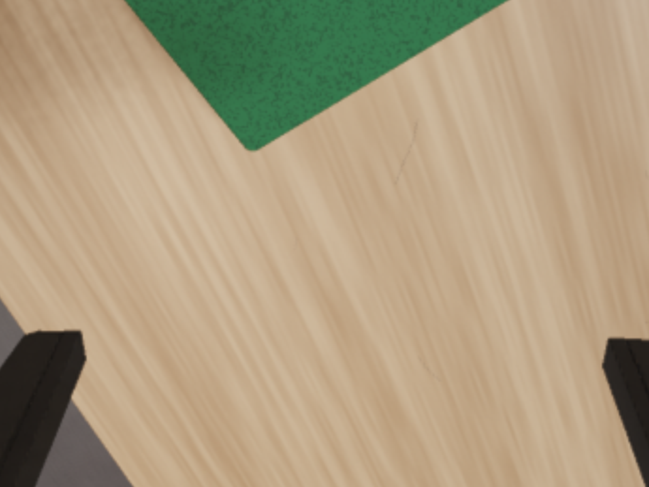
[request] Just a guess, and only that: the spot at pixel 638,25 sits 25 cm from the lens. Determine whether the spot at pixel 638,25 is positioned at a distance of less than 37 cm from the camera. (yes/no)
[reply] Yes
